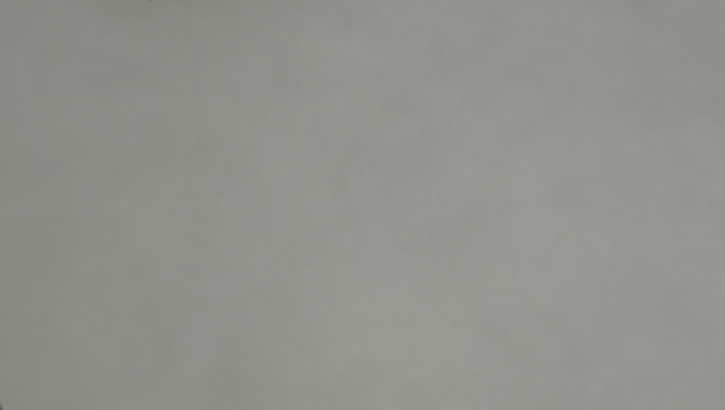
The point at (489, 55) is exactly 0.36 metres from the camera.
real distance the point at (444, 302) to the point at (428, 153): 0.06 metres.
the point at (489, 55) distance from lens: 0.36 metres.
